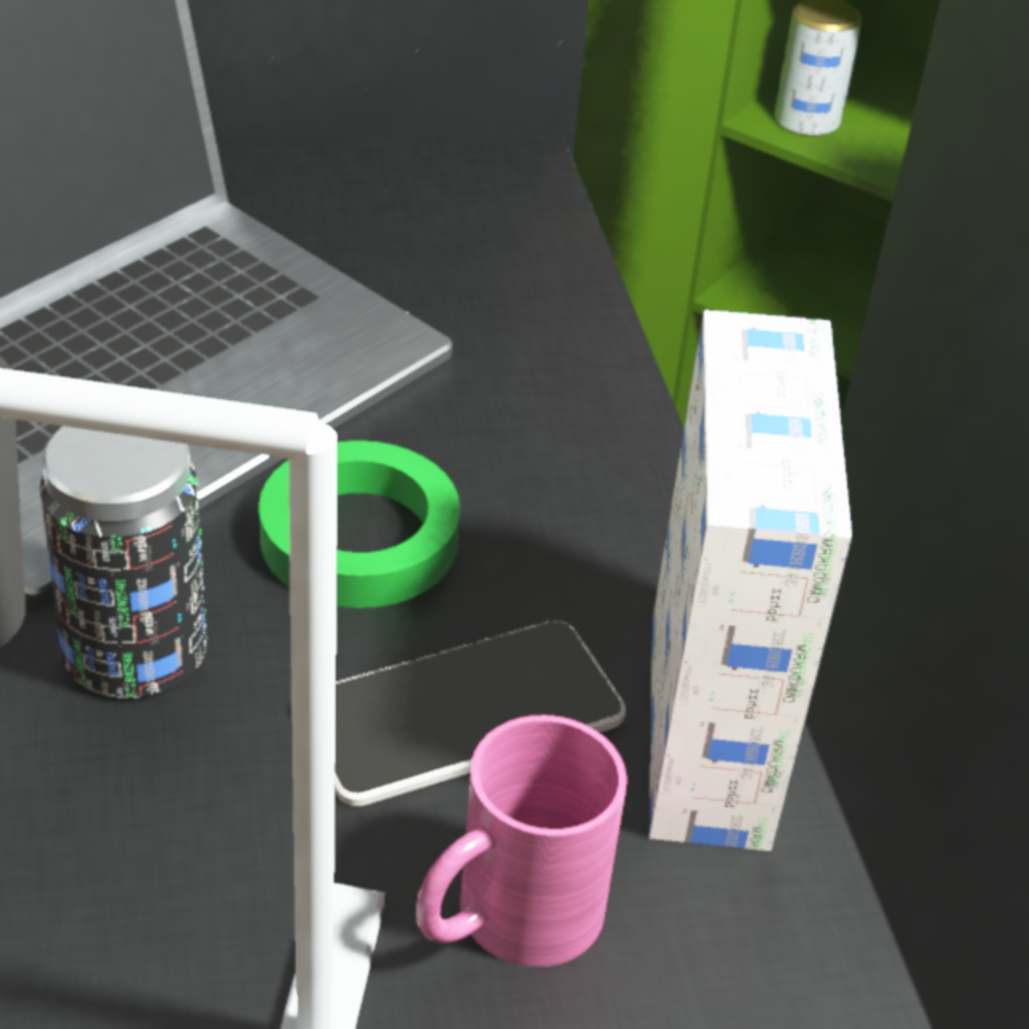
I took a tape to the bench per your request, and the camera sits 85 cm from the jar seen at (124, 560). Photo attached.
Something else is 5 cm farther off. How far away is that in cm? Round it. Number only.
90
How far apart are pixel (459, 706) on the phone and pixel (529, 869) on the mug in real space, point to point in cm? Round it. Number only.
15
